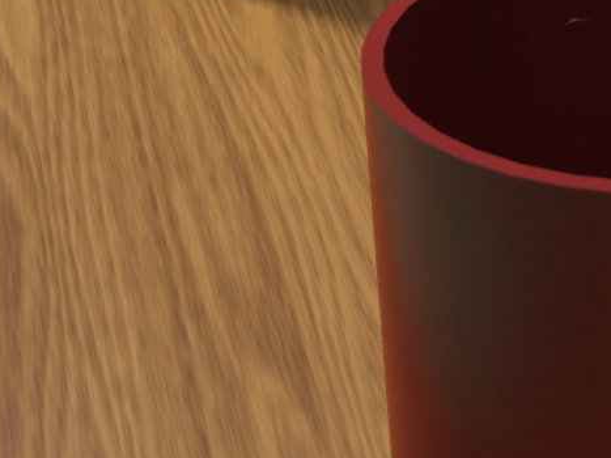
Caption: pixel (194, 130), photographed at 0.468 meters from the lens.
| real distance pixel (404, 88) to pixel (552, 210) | 0.055 meters. |
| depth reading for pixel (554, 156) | 0.333 meters. |
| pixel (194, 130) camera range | 0.468 meters. |
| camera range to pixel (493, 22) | 0.317 meters. |
